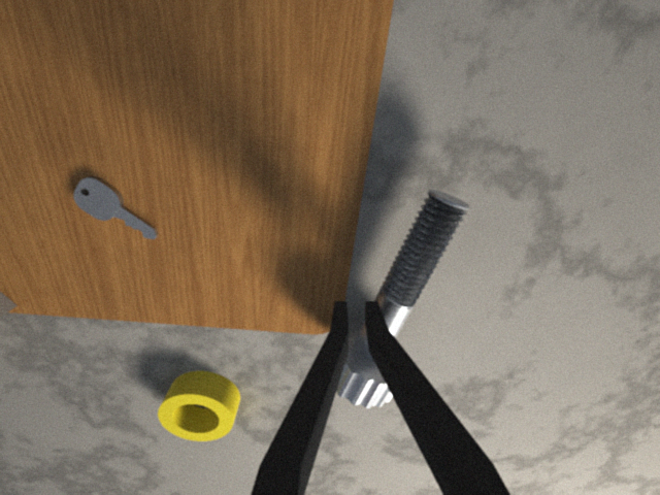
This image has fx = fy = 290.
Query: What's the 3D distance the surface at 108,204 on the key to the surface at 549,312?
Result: 0.269 m.
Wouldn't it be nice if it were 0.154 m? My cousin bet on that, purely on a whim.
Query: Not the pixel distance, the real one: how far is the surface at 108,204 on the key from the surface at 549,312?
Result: 0.269 m.
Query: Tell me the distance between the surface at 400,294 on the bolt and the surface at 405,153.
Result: 0.07 m.
